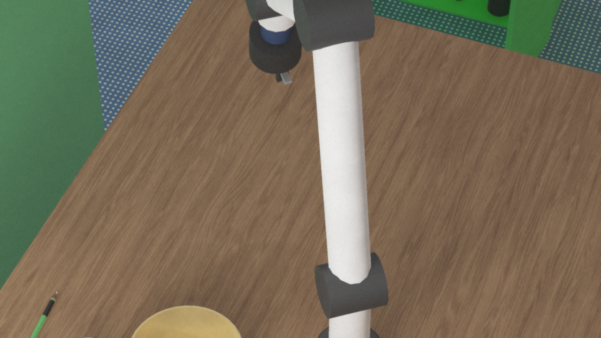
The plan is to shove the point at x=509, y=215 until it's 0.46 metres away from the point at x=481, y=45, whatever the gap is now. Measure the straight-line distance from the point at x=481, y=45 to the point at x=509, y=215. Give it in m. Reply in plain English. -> That's roughly 0.41 metres.
